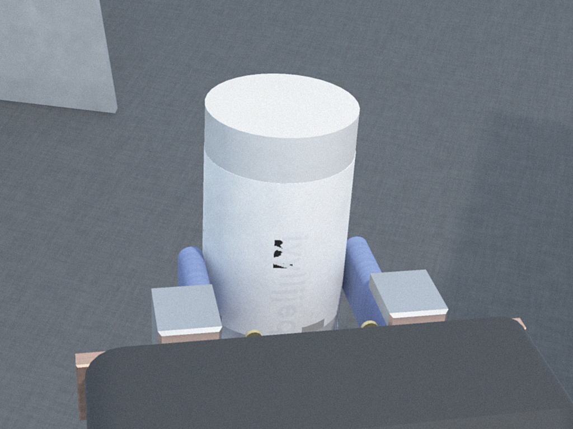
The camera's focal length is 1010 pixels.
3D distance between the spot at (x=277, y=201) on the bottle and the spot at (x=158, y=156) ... 135.4 centimetres
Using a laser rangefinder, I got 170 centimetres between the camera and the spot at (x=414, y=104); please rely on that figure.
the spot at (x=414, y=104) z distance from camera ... 170 centimetres
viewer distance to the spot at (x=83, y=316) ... 139.5 centimetres
